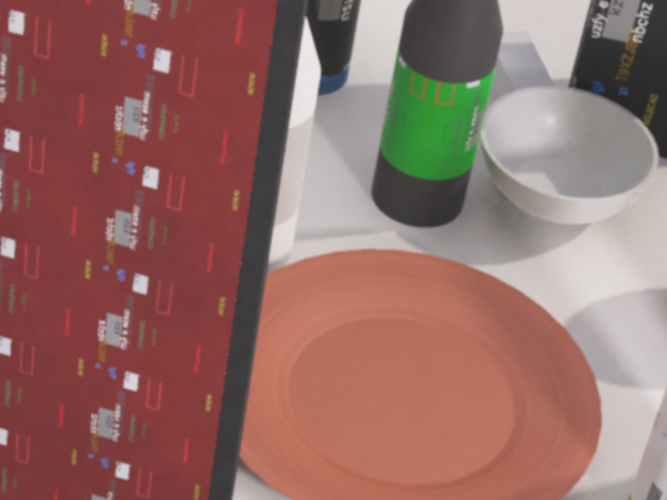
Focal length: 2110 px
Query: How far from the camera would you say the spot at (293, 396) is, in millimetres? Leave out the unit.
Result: 1201
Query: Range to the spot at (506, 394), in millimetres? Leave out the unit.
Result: 1224
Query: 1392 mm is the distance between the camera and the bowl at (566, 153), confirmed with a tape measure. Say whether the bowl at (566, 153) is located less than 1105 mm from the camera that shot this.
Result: No.
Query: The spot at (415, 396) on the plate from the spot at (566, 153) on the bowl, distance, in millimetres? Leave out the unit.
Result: 254
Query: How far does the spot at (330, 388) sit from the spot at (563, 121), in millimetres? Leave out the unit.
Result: 288
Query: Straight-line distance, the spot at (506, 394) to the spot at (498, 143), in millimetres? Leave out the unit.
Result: 211
